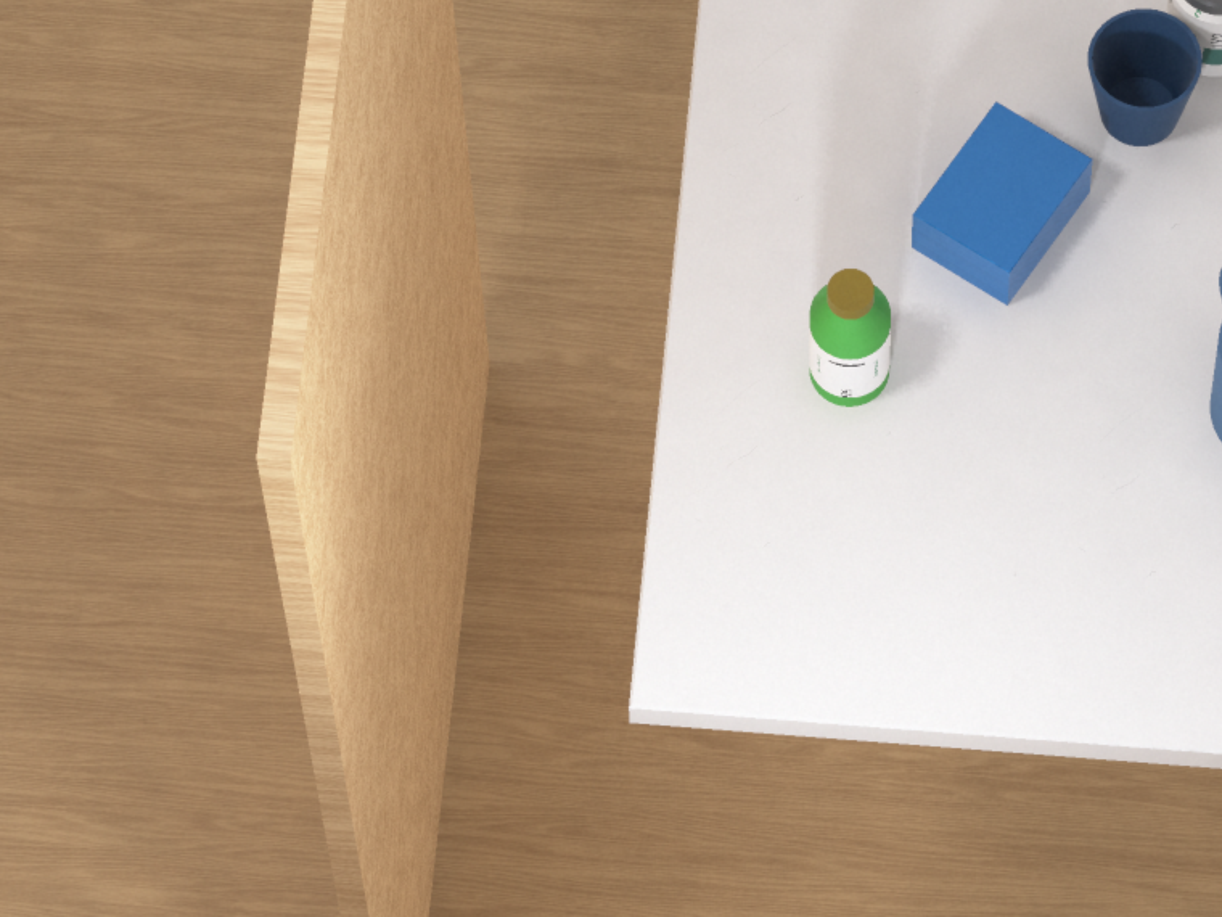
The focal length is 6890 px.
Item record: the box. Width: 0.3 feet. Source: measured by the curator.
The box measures 0.3 feet across.
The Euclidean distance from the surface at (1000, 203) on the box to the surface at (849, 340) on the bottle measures 0.6 feet.
